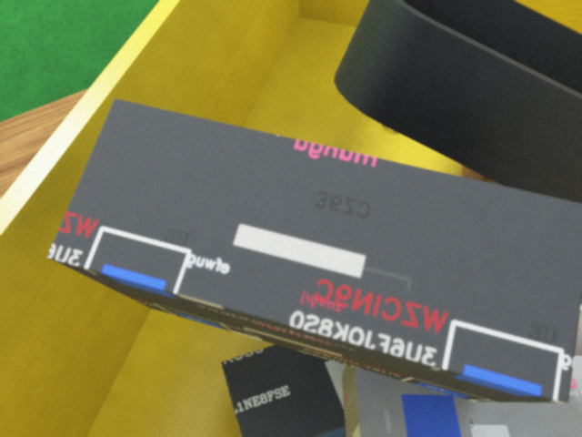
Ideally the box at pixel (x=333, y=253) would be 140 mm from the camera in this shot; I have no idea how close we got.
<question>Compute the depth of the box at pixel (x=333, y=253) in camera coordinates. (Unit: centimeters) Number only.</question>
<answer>17.2</answer>
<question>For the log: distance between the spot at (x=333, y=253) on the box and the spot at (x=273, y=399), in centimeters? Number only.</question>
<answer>14.3</answer>
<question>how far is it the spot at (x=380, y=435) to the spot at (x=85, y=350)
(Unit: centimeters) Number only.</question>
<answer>16.8</answer>
